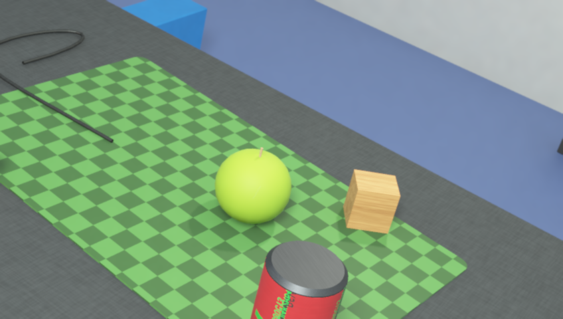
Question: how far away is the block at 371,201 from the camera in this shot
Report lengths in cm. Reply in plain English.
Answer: I'd say 96.7 cm.

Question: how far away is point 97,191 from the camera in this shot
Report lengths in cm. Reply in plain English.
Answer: Around 94.6 cm.

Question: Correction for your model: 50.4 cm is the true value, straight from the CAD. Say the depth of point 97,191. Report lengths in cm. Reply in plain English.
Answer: The answer is 50.4 cm.

